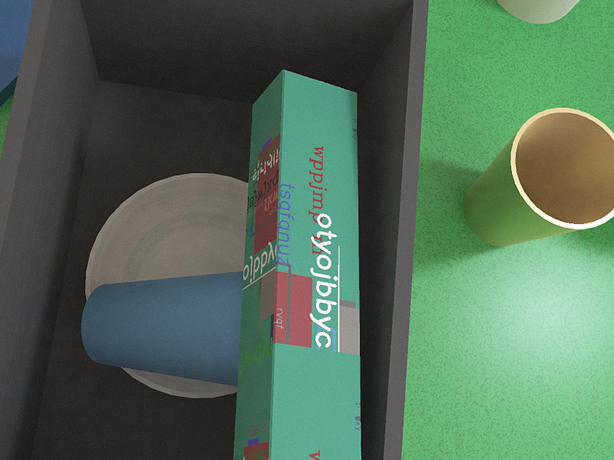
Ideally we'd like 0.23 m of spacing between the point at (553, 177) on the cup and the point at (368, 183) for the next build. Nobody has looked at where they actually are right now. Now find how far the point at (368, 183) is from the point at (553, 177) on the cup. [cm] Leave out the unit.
16.5
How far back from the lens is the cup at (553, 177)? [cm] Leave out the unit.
52.6
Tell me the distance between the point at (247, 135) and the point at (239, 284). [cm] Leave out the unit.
17.5
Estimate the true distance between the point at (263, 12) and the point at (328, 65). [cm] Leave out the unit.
7
